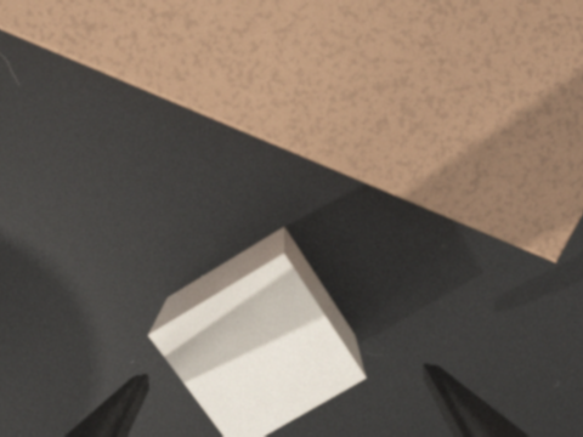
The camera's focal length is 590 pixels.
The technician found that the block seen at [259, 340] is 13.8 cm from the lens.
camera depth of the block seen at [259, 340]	13.8 cm
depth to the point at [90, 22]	11 cm
